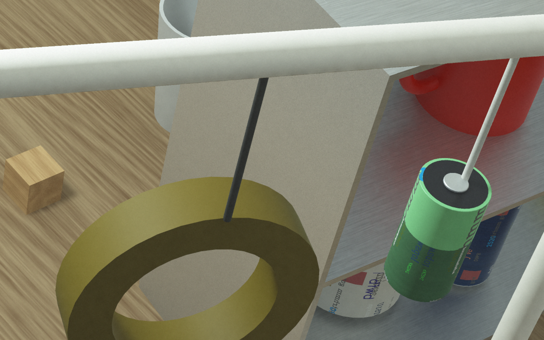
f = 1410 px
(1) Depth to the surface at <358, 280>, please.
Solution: Roughly 39.3 inches.
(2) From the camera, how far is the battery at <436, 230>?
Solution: Its depth is about 24.1 inches.
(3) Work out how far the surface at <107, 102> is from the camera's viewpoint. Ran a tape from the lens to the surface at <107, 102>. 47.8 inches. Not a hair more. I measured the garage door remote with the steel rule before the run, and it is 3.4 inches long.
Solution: No need to estimate: it's 47.8 inches.
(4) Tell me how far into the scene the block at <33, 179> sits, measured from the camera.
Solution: 42.7 inches from the camera.
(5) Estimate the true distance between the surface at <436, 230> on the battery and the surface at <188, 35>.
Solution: Straight line: 23.4 inches.
